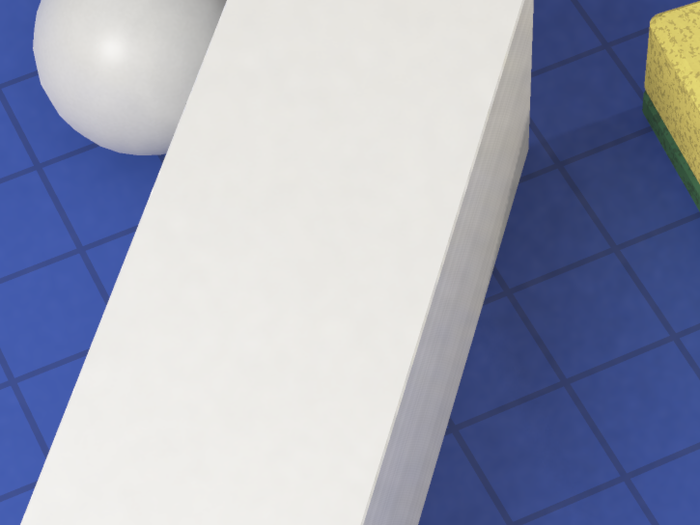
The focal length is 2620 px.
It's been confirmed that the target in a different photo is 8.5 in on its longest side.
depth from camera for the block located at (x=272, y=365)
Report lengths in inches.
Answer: 16.4
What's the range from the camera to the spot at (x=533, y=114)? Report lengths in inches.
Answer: 20.2
